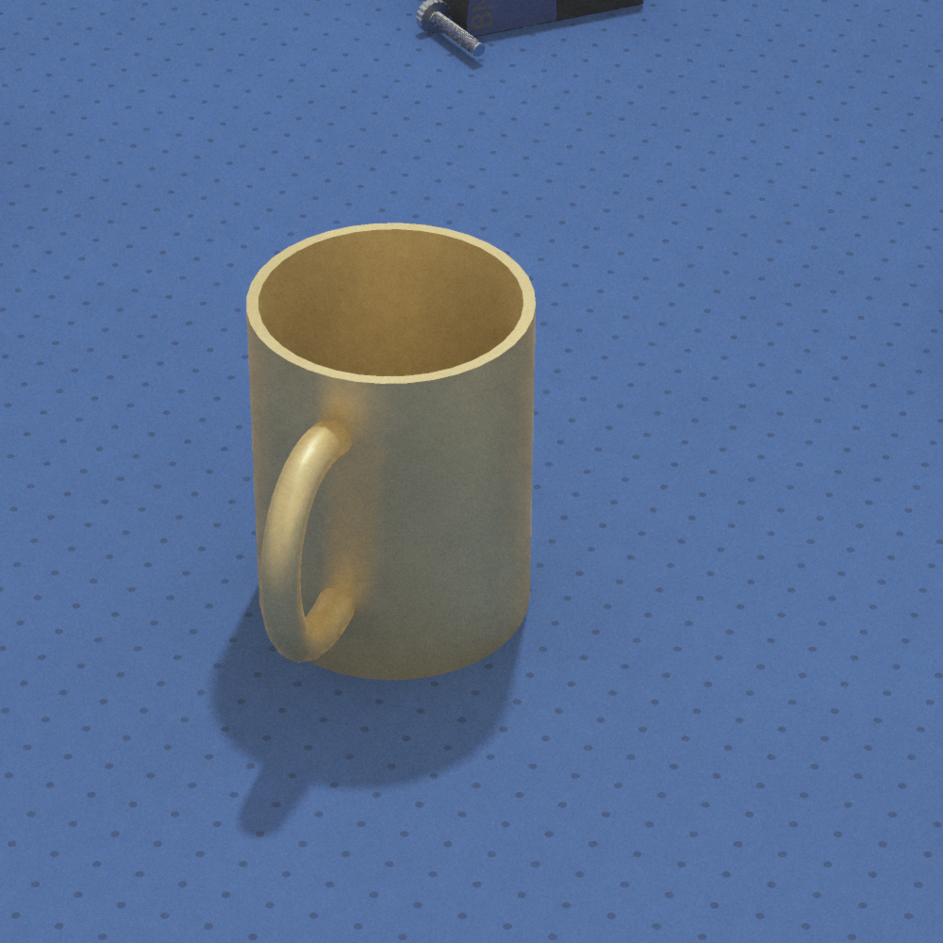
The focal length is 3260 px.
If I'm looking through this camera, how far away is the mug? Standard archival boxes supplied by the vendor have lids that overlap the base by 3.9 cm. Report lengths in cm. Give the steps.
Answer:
True size ≈ 7.1 cm
Edge pixels: (253, 451), (532, 451)
Apparent size = 532 - 253 = 279 px
Depth = focal length · true size / apparent size = 3260 · 7.1 / 279 = 83.0 cm
